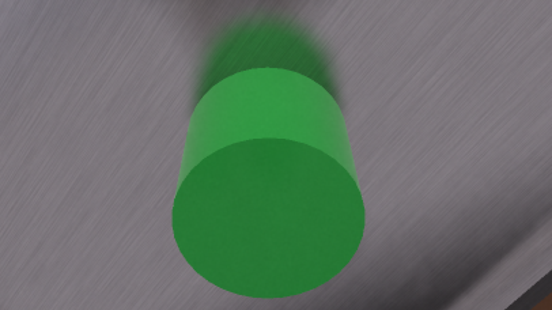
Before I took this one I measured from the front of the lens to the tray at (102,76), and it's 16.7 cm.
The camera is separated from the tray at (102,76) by 16.7 cm.
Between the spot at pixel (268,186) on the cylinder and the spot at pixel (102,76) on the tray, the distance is 5.3 cm.
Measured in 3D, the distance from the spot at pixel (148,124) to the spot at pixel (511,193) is 9.4 cm.
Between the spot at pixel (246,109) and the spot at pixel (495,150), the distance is 6.8 cm.
